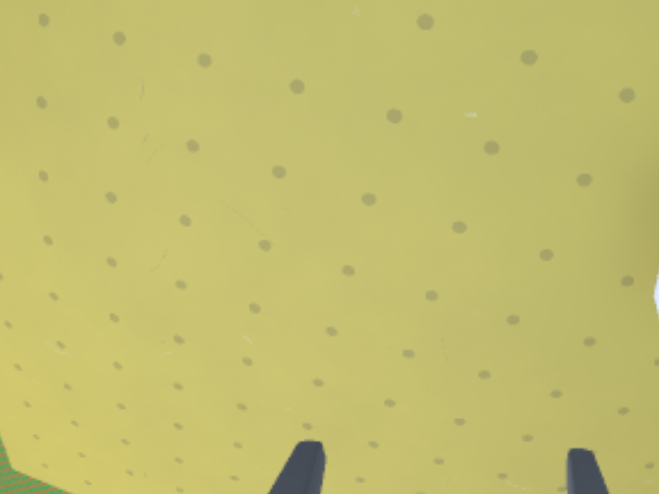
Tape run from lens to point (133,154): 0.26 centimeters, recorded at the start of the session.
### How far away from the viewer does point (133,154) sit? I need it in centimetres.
It looks closer to 28.5 centimeters, so I'd double-check that 0.26 centimeters.

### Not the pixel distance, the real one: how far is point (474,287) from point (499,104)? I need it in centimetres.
Straight line: 8.8 centimeters.

